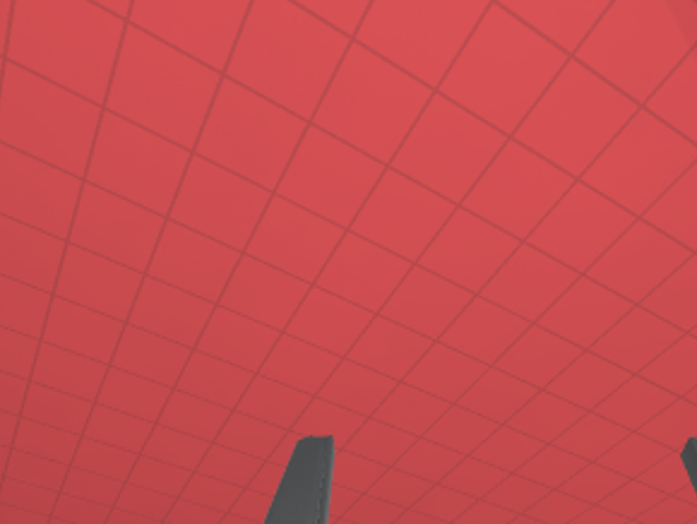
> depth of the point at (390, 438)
Around 11.3 inches.
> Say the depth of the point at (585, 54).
Around 7.2 inches.
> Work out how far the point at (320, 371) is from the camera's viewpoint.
Around 10.4 inches.
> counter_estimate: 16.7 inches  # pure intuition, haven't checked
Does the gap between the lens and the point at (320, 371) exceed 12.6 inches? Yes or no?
No.
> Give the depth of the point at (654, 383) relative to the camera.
Around 10.1 inches.
